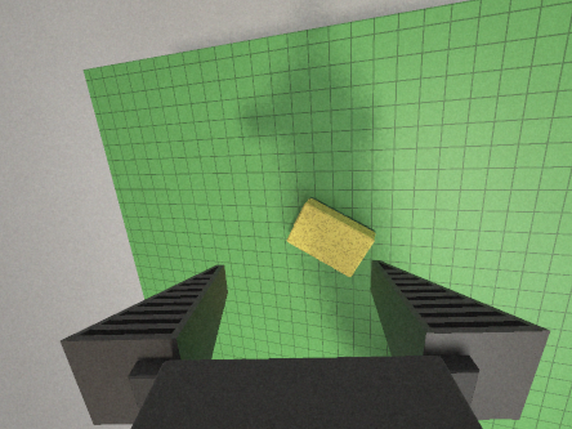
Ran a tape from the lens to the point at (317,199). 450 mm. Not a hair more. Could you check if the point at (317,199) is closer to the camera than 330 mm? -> no
